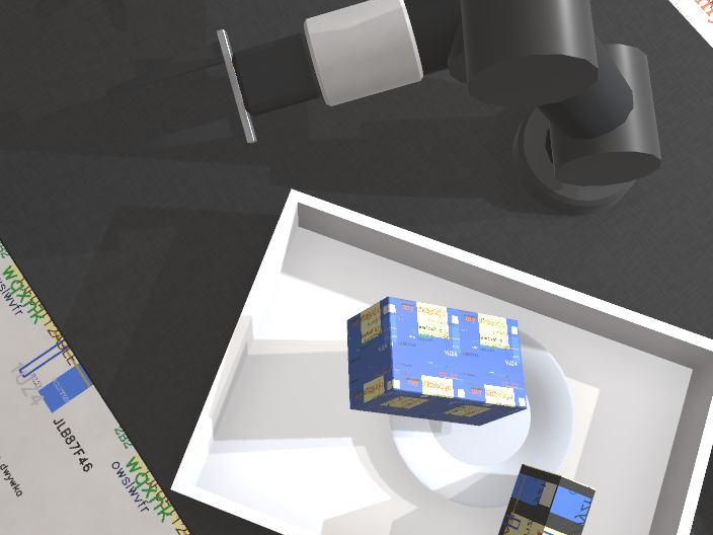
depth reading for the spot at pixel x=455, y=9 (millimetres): 811
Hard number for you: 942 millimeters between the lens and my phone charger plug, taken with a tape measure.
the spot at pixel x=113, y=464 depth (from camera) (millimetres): 1546
